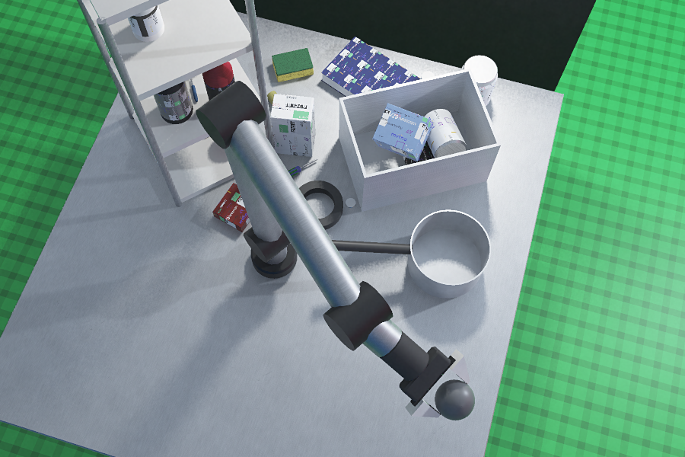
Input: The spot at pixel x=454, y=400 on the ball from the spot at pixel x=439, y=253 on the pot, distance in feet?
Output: approx 1.7 ft
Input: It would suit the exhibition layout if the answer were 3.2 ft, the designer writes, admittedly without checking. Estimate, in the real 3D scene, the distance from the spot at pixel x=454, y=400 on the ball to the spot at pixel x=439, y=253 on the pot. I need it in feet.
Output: roughly 1.7 ft
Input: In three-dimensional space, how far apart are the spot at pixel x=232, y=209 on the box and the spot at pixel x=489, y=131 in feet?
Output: 1.9 ft or so.
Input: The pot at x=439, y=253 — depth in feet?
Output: Around 5.8 ft.
